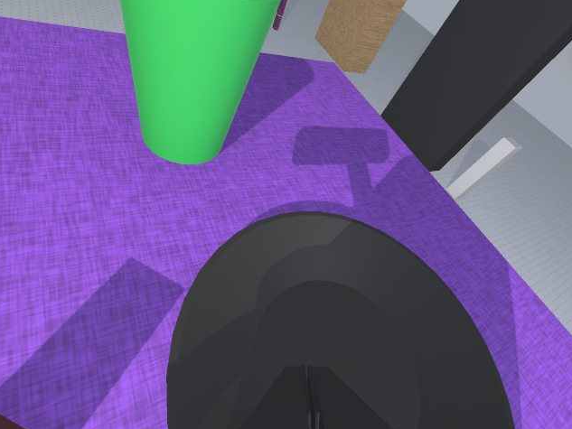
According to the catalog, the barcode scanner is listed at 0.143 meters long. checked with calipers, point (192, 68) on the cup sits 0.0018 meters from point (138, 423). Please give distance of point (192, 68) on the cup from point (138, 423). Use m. About 0.147 meters, going by the photo. Is 0.0018 meters a typo?
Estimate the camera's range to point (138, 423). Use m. About 0.11 meters
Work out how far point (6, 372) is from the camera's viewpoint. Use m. About 0.106 meters
